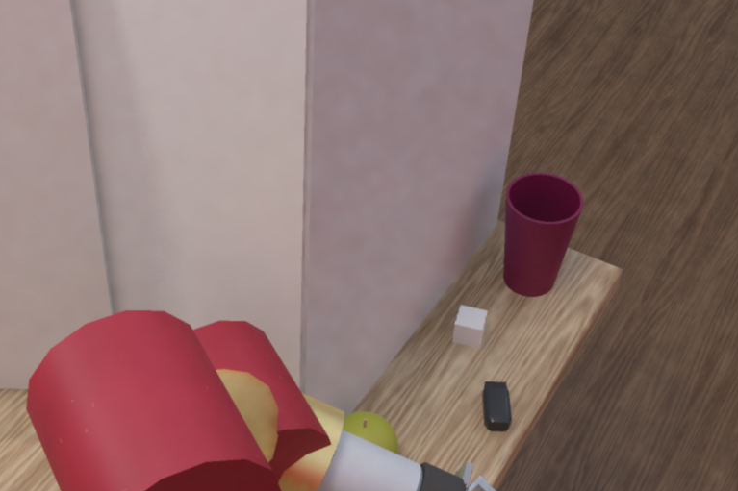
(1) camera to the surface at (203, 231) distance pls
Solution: 39.6 in.
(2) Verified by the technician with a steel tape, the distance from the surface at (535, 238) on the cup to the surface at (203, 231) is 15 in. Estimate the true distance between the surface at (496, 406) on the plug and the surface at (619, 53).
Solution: 85.5 in.
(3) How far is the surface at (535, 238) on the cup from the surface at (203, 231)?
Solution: 15 in.
